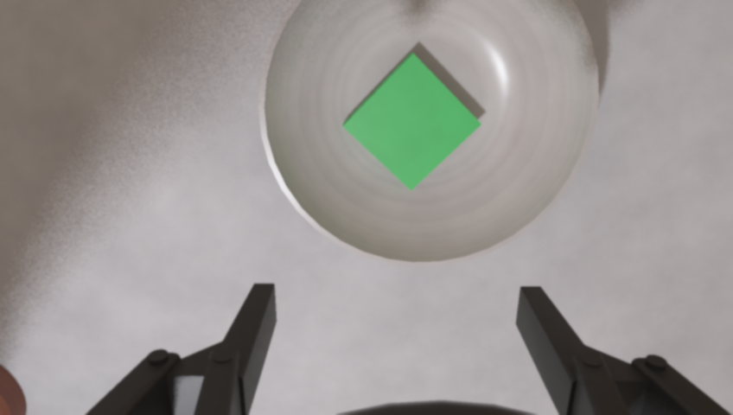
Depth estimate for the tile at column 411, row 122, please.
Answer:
around 304 mm
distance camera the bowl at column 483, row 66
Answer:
around 303 mm
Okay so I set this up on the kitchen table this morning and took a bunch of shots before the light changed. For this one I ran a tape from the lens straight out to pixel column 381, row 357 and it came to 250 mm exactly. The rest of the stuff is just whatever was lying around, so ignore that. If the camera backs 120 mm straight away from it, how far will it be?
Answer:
370 mm
